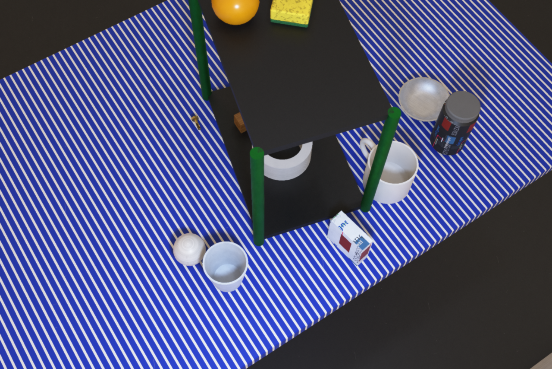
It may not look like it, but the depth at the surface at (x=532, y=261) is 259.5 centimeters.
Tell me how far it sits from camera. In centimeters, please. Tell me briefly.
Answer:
According to the information above, 259.5 centimeters.
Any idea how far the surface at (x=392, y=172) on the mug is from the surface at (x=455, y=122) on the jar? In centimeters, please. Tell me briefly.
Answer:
Straight line: 18.7 centimeters.
